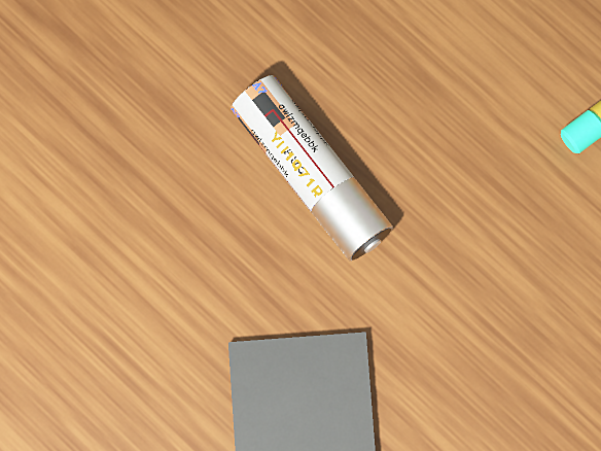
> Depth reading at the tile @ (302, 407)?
around 0.777 m
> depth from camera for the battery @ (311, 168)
around 0.781 m
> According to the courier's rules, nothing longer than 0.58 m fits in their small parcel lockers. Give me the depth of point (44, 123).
around 0.806 m
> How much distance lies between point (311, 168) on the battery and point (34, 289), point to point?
around 0.101 m
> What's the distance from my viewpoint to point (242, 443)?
around 0.775 m
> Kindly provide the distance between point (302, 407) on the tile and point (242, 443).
around 0.023 m
